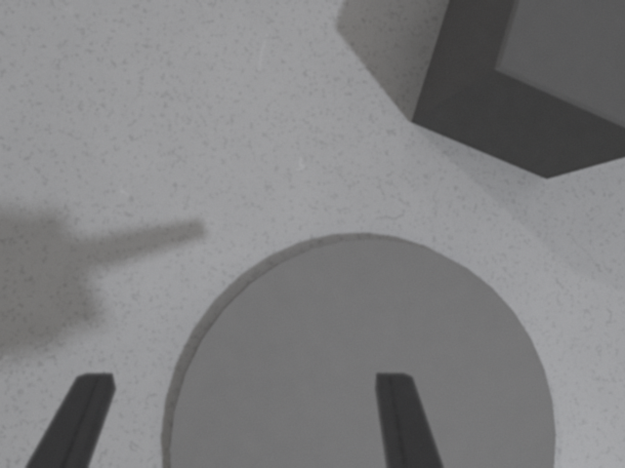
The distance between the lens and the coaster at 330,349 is 16 centimetres.
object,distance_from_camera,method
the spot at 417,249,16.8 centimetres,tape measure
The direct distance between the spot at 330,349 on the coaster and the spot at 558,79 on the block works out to 8.3 centimetres.
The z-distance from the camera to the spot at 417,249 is 16.8 centimetres.
